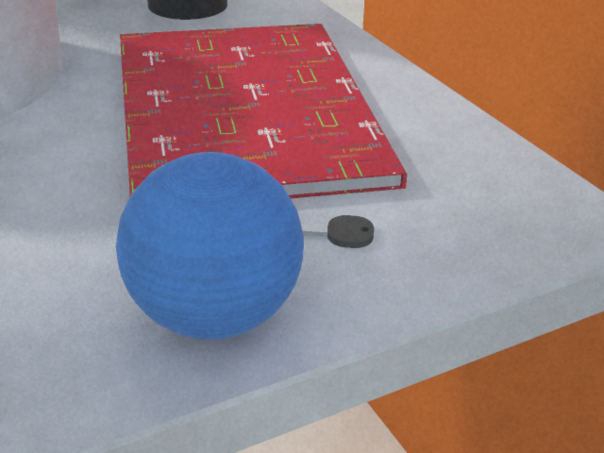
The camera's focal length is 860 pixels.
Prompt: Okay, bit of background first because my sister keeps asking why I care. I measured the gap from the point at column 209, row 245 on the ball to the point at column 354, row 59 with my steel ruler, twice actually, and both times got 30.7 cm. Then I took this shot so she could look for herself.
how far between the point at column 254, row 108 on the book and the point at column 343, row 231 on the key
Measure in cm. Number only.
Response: 12.3

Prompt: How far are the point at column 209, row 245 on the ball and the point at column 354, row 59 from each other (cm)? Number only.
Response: 30.7

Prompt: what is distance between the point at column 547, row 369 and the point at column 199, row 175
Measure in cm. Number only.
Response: 83.3

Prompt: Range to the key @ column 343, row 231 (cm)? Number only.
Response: 40.7

